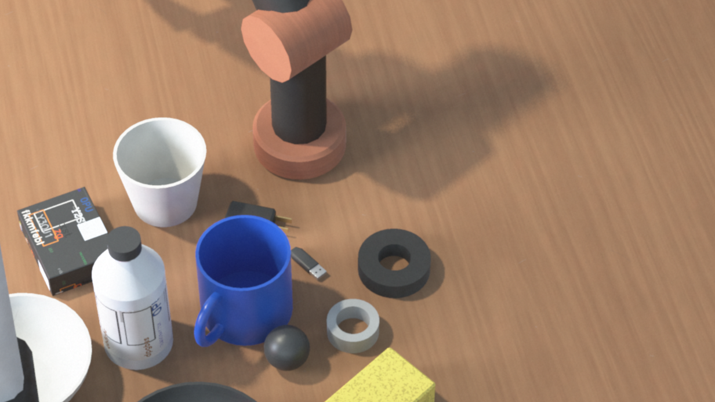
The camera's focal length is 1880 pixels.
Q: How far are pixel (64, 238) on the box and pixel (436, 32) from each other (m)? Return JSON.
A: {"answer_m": 0.5}
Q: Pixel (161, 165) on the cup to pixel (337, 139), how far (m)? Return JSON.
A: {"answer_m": 0.2}
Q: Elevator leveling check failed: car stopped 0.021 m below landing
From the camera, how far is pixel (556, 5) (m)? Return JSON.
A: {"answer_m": 2.1}
